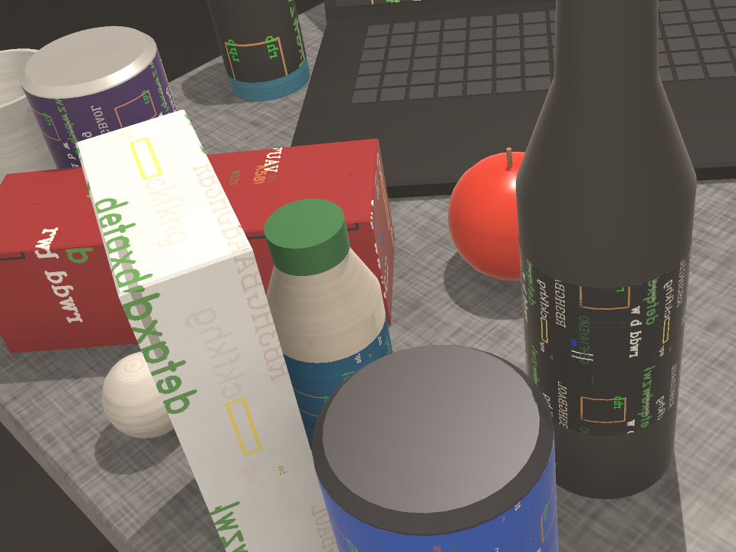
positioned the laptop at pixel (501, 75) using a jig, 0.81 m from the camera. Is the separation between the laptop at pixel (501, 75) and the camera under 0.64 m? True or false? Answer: false
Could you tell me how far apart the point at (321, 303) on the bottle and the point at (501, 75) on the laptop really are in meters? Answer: 0.419
